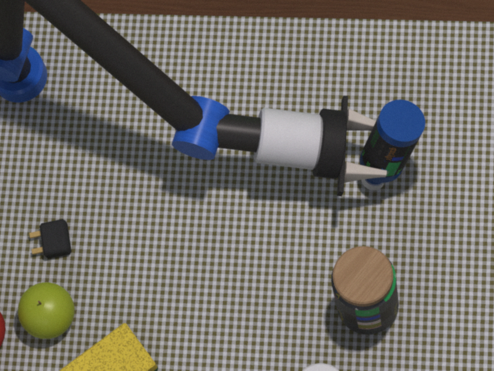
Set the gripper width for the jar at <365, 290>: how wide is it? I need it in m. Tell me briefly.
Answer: The jar at <365, 290>: about 0.07 meters.
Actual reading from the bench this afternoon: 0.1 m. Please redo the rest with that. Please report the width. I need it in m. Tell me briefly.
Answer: It's 0.1 meters.
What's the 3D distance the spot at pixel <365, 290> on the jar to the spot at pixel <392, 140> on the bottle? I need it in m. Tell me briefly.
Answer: Straight line: 0.24 meters.
